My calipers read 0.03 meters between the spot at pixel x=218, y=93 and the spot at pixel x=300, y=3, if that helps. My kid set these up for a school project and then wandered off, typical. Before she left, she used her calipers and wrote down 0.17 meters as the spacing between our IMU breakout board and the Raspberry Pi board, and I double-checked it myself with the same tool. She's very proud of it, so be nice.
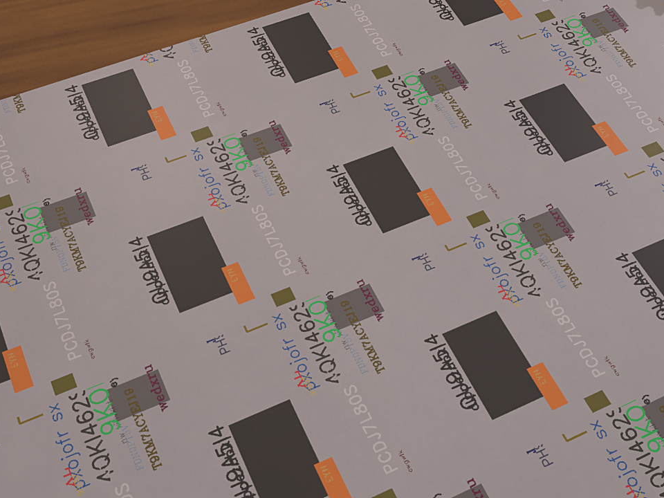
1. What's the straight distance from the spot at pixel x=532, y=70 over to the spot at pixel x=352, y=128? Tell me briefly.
It comes to 0.04 meters.
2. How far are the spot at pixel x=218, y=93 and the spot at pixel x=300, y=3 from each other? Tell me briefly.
0.03 meters, going by the figure you gave.
